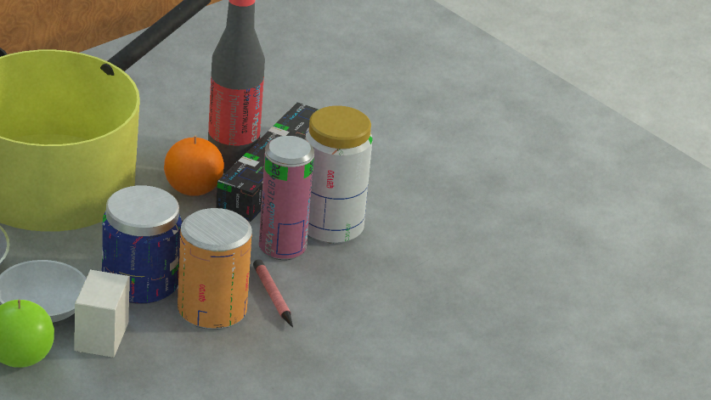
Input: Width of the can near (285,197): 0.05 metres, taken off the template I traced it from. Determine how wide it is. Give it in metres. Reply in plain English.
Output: The true width of the can near (285,197) is 0.05 metres.
